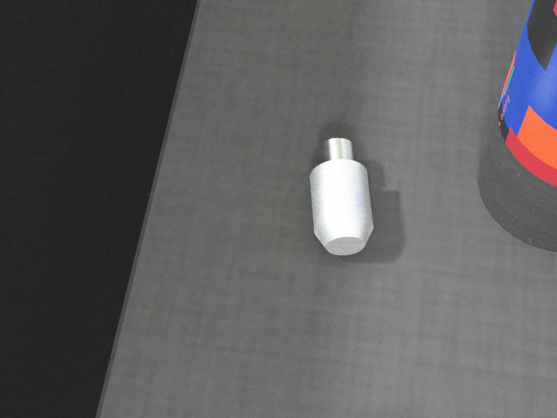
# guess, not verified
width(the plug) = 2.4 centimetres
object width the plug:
2.1 centimetres
